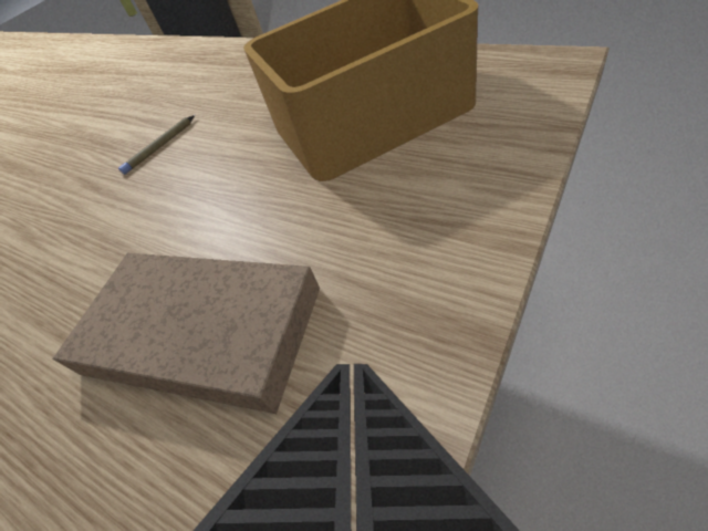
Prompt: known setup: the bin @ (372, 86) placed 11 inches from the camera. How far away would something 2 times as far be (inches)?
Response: That comes to 22 inches.

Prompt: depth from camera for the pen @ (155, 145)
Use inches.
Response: Measured from the camera, the pen @ (155, 145) is 15.4 inches away.

